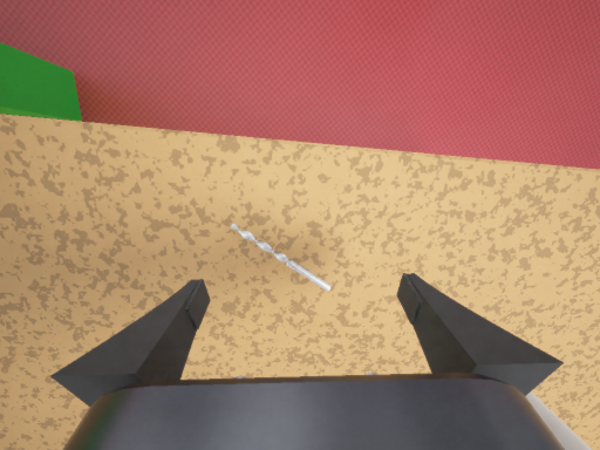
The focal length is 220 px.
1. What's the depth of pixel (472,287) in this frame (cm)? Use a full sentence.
Along the camera's viewing axis, pixel (472,287) is 15.5 cm out.
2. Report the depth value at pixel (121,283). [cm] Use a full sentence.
Along the camera's viewing axis, pixel (121,283) is 14 cm out.
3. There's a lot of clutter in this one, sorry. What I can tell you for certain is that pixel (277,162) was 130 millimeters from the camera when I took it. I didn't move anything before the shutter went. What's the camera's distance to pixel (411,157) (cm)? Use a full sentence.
The range from the camera to pixel (411,157) is 13.3 cm.
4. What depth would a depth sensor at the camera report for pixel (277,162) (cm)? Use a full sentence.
The camera sees pixel (277,162) at a depth of 13 cm.
